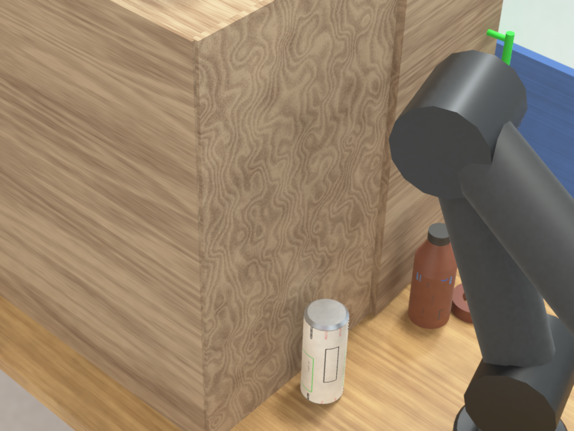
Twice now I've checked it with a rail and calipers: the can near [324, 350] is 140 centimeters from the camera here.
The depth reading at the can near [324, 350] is 140 centimeters.
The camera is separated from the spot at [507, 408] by 128.7 centimeters.
